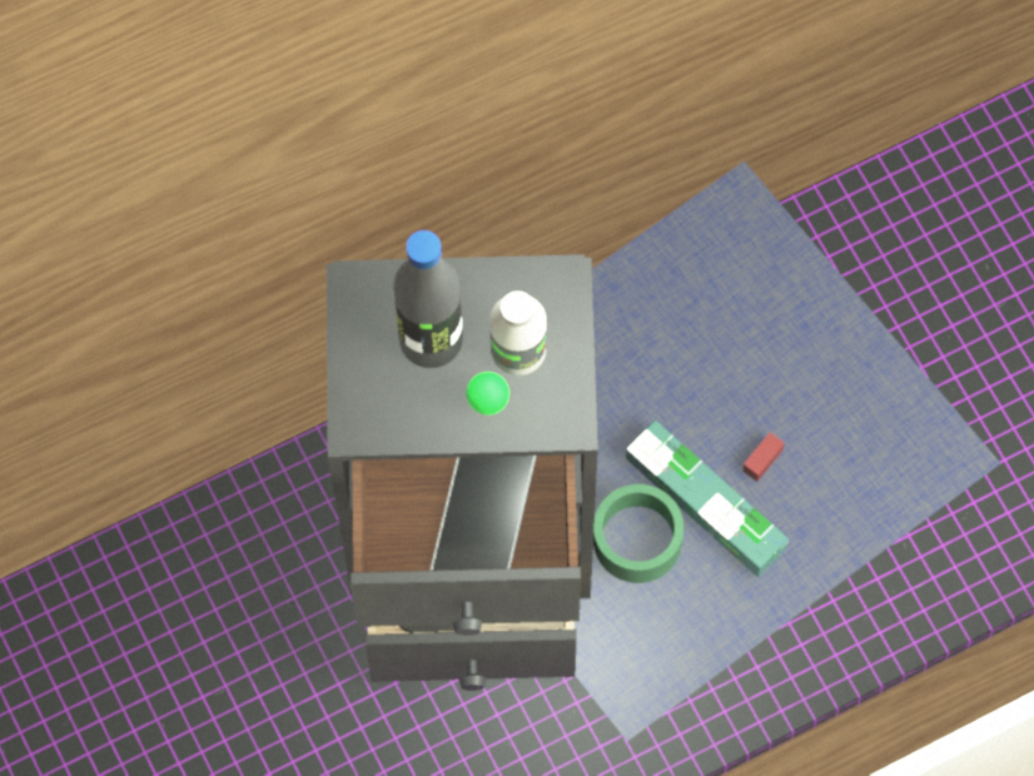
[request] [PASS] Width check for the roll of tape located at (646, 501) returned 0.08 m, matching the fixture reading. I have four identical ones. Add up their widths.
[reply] 0.32 m
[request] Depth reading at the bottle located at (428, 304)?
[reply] about 2.8 m
